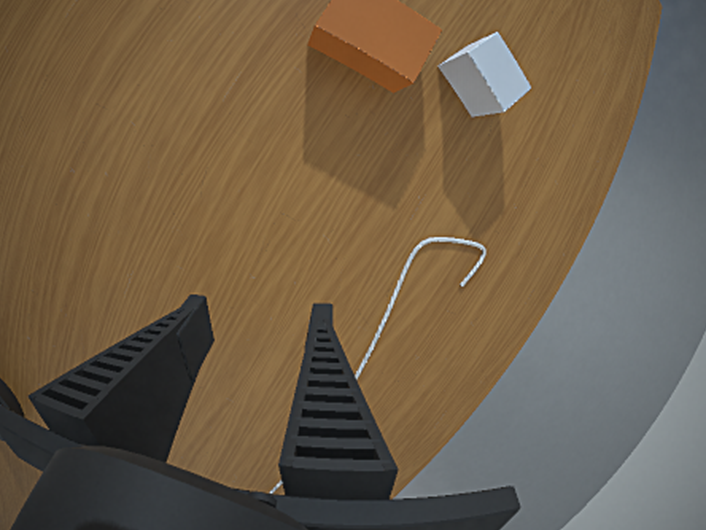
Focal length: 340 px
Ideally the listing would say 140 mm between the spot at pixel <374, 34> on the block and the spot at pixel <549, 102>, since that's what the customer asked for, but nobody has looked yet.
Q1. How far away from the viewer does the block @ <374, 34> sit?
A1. 166 mm

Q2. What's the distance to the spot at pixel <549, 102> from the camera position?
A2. 246 mm

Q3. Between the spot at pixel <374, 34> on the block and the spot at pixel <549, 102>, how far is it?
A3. 185 mm

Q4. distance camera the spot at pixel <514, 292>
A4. 292 mm

